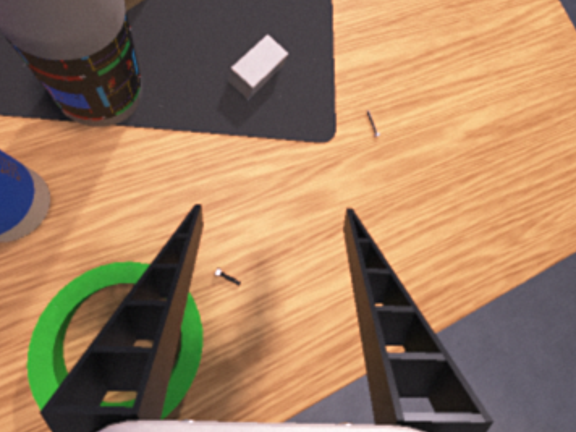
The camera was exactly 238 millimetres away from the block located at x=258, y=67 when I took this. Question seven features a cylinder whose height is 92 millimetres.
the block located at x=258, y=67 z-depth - 238 millimetres
